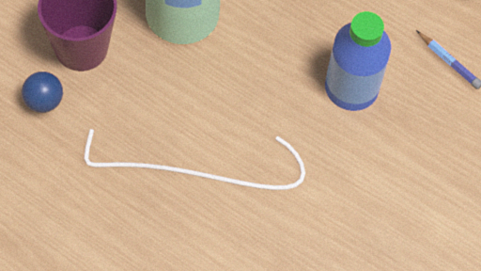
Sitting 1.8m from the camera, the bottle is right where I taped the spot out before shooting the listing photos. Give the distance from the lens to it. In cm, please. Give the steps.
Distance from the camera ≈ 180.0 cm (as stated)
No estimate is needed, so the answer is 180.0 cm.
